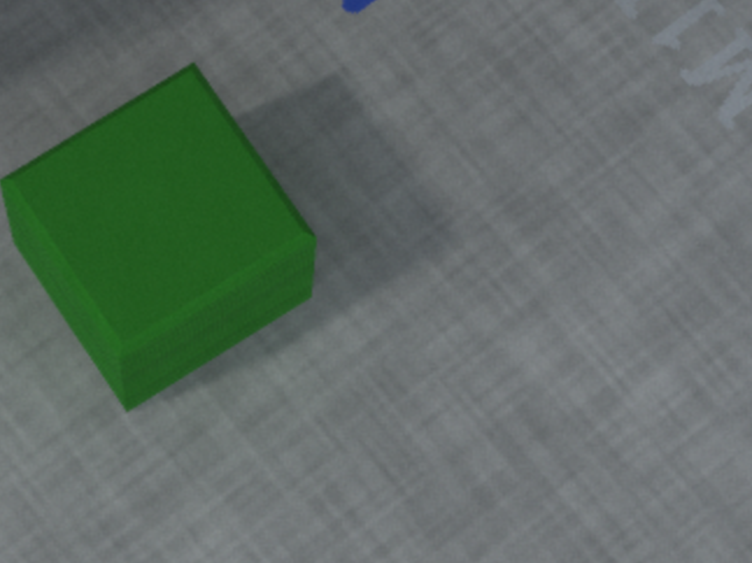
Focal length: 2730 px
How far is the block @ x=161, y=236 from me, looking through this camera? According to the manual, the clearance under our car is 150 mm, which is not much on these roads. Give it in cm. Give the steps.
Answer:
Real span ≈ 3.8 cm
Edges: (54, 302), (267, 168)
Apparent span = √((267 − 54)² + (302 − 168)²) = 252 px
Distance from the camera = focal length × real span / apparent span = 2730 × 3.8 / 252 = 41.2 cm
